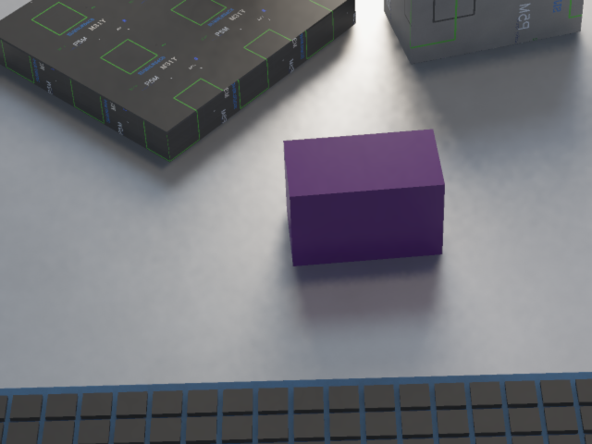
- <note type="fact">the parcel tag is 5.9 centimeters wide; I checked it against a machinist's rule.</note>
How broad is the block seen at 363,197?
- ~9 centimeters
